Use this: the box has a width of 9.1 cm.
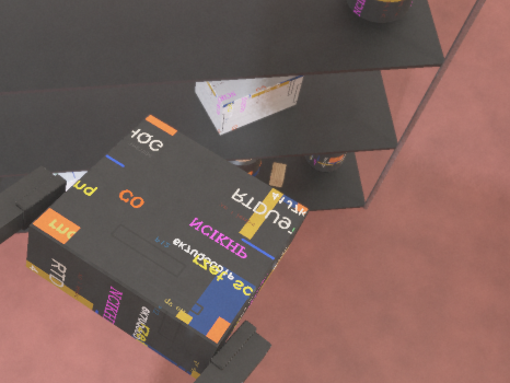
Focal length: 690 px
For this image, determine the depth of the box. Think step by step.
True size ~ 9.1 cm (from the question)
Endpoints: (79, 180), (255, 296)
Size in pixels = sqrt((255 - 79)**2 + (296 - 180)**2) = 211 px
Depth = focal length * true size / size in pixels = 690 * 9.1 / 211 = 29.8 cm
